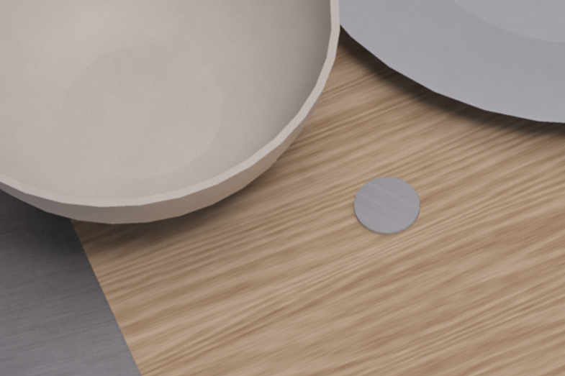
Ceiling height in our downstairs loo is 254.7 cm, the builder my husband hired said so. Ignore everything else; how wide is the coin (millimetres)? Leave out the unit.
25
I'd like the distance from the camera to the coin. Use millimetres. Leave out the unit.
723
